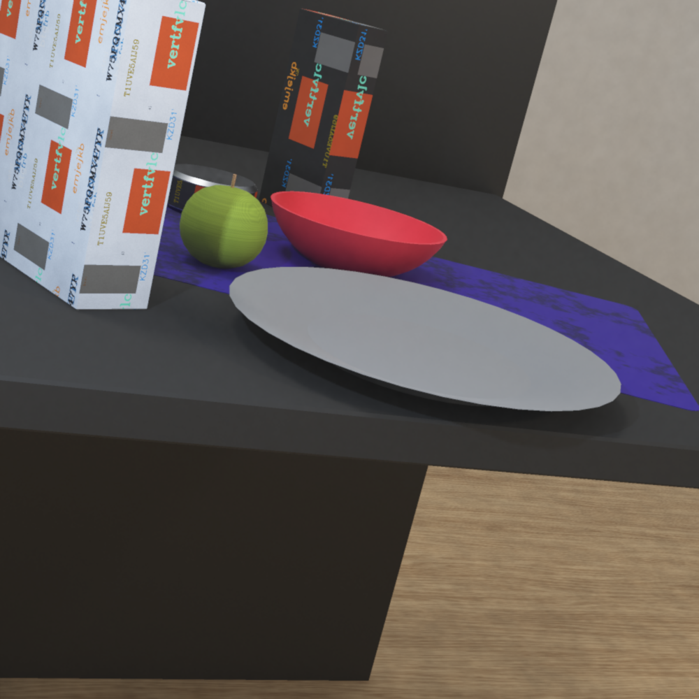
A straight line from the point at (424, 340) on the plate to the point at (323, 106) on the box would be 15 in long.
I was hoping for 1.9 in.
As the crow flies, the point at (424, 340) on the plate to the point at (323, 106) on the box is 15 in.
